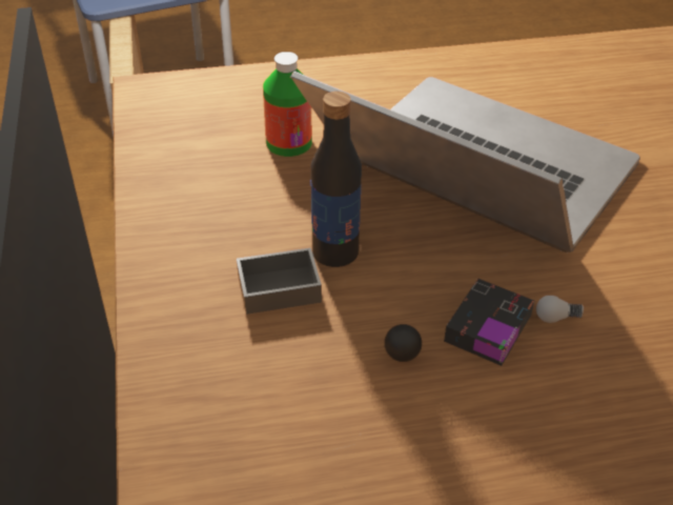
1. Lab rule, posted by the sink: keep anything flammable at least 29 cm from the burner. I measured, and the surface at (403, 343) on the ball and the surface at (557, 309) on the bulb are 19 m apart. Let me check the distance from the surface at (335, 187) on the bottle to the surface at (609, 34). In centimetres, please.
They're about 75.5 cm apart.
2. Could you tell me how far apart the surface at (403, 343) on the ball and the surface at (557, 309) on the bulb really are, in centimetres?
Roughly 19.4 cm. The 19 m figure must have the wrong number or unit.
